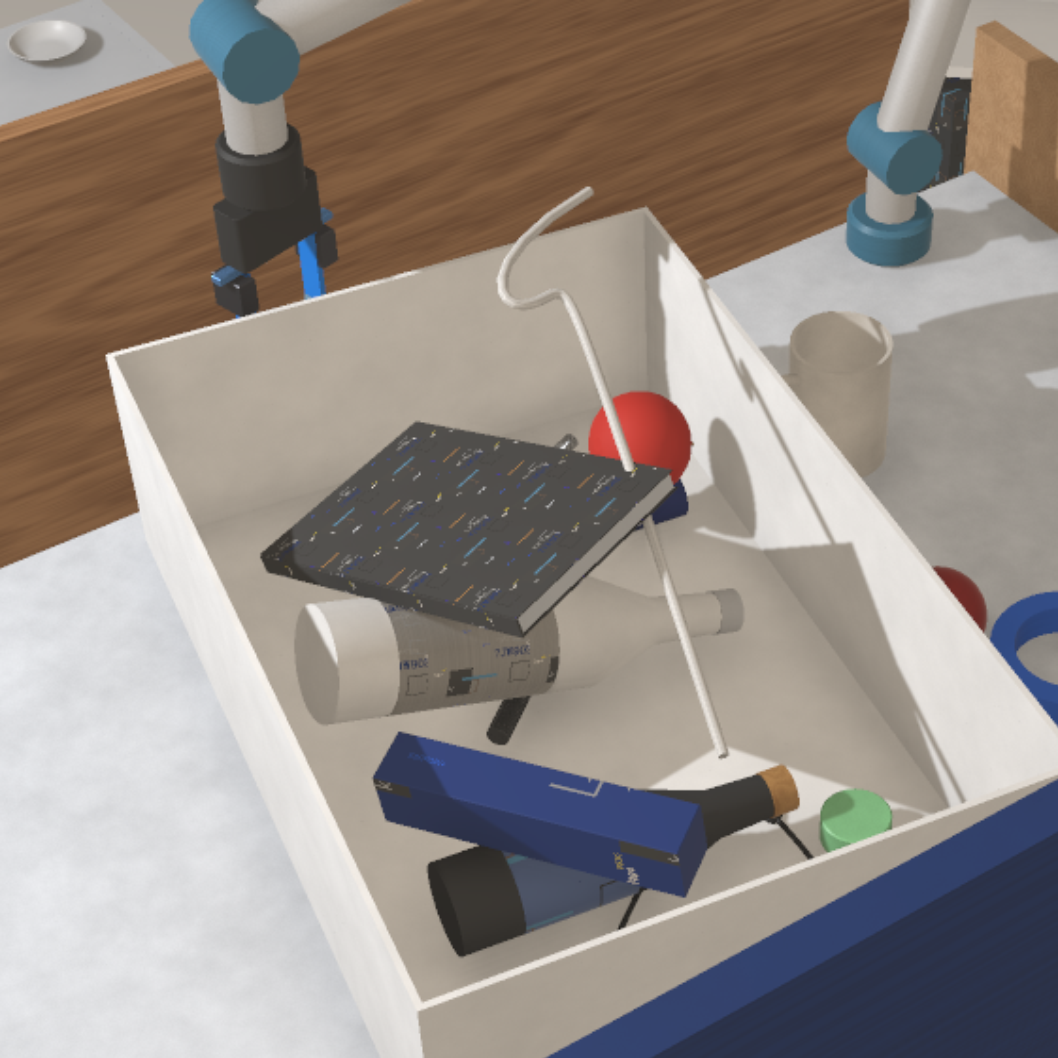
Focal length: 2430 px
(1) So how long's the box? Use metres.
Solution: 0.2
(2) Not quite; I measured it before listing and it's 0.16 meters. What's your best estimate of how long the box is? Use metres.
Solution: 0.16
